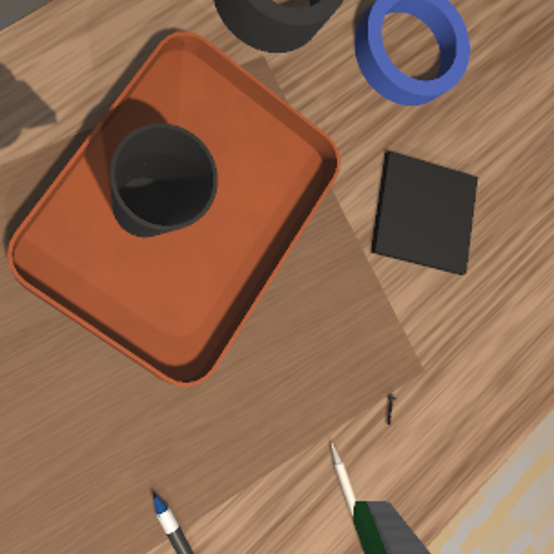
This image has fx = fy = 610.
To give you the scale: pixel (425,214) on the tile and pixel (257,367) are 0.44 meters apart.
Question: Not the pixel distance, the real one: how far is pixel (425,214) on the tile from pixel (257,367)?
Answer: 0.44 meters

